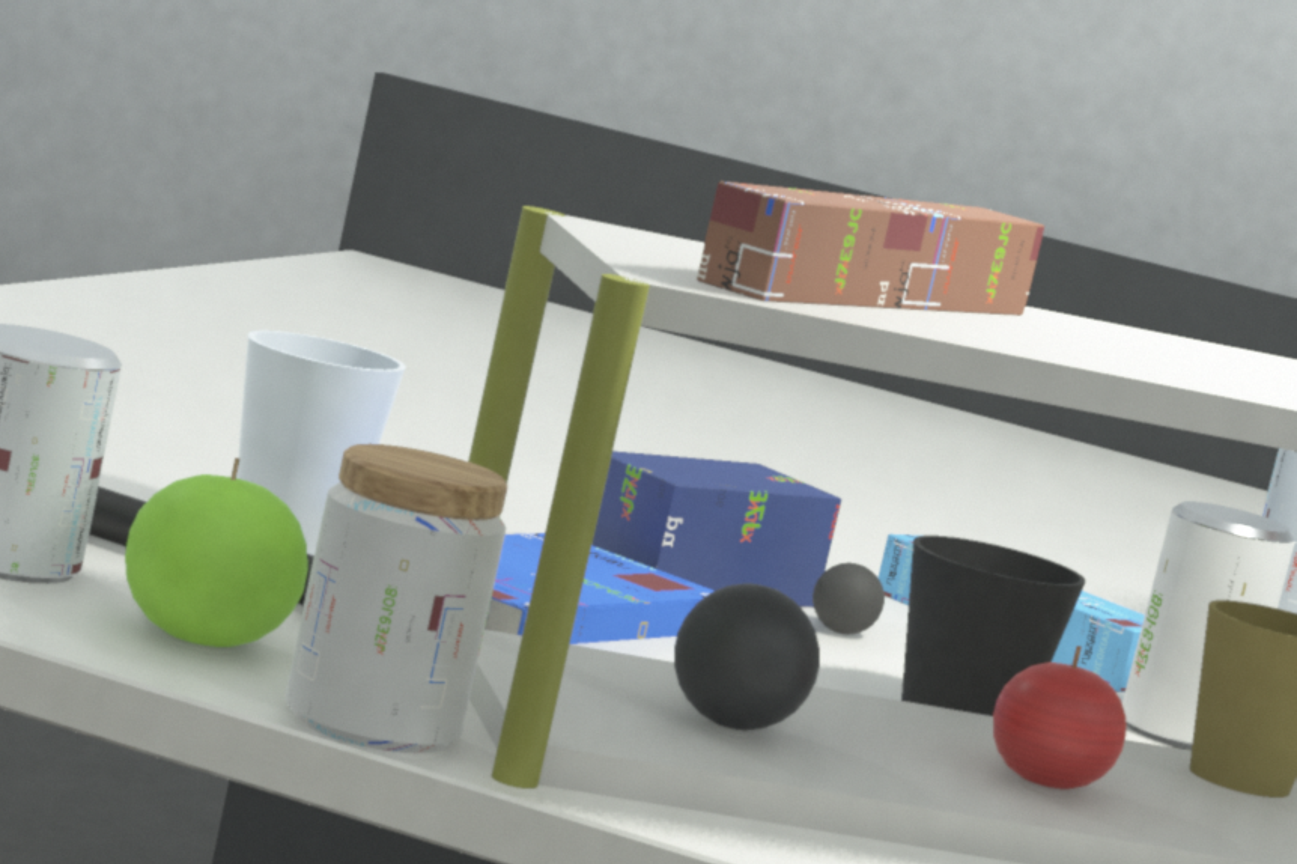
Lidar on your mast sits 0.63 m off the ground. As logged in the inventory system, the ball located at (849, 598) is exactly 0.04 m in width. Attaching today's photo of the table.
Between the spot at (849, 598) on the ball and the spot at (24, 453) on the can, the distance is 0.53 m.
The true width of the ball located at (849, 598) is 0.04 m.
